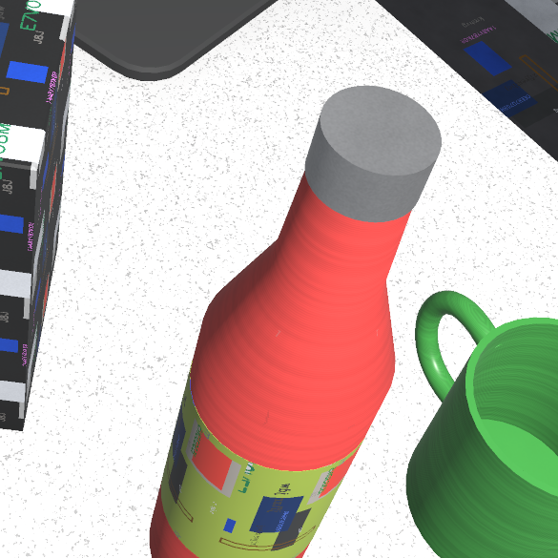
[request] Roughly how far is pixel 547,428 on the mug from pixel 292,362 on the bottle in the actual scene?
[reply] 220 millimeters.
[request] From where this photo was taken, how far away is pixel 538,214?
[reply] 593 millimeters.
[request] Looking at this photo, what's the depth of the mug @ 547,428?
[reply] 494 millimeters.
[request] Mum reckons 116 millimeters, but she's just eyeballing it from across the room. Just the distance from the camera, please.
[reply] 494 millimeters.
